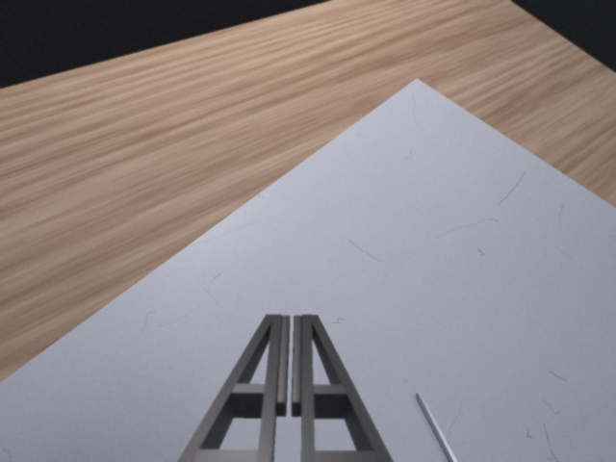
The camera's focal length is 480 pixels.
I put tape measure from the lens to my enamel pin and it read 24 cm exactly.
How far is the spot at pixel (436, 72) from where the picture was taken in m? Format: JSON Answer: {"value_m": 0.371}
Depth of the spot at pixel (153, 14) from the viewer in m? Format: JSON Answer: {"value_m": 1.48}
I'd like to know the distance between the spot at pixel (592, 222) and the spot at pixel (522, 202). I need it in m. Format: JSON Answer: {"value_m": 0.047}
